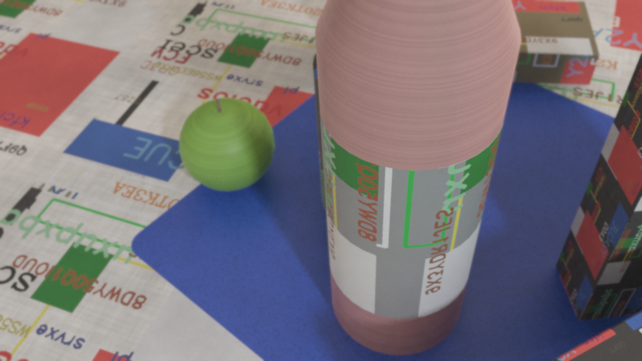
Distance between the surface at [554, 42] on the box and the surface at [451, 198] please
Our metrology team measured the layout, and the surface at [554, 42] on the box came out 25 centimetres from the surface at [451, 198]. 25 centimetres
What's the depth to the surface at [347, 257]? around 26.6 centimetres
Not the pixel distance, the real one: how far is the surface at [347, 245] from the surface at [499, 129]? around 7.9 centimetres
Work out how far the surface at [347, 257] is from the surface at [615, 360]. around 10.6 centimetres
